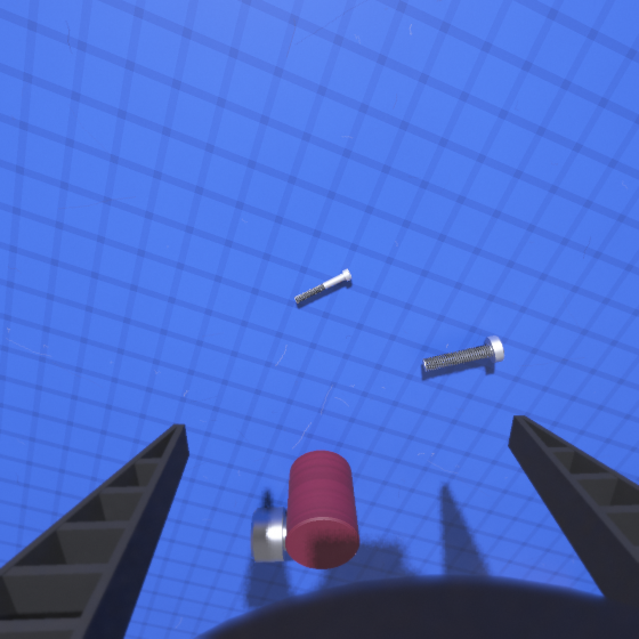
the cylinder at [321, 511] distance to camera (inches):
6.9
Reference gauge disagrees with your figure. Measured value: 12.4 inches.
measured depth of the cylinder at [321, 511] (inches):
12.4
